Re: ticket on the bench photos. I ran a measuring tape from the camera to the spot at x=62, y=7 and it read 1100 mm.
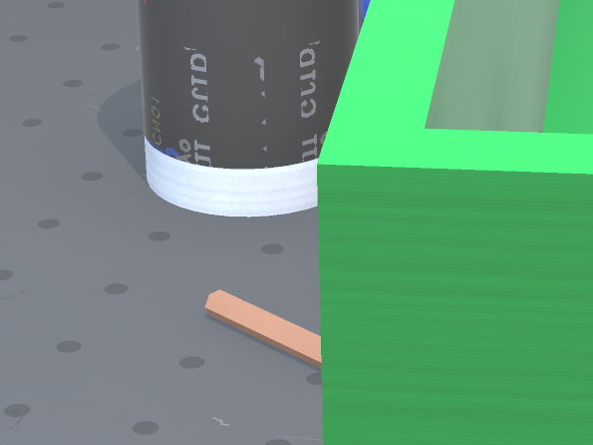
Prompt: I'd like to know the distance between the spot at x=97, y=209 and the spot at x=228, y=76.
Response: approximately 78 mm

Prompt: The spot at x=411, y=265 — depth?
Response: approximately 388 mm

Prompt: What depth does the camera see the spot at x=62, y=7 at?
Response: 1100 mm

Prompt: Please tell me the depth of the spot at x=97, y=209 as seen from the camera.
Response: approximately 898 mm

